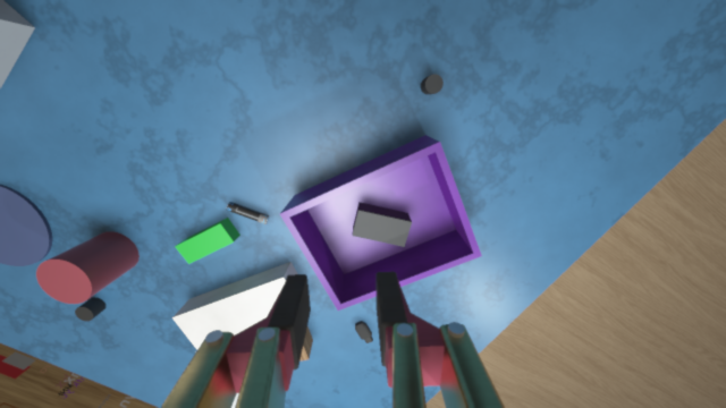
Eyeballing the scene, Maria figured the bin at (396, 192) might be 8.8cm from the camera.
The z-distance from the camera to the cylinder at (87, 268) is 27.3cm.
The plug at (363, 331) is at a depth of 35.6cm.
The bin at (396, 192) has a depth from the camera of 30.1cm.
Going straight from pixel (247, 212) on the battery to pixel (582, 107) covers 35.5cm.
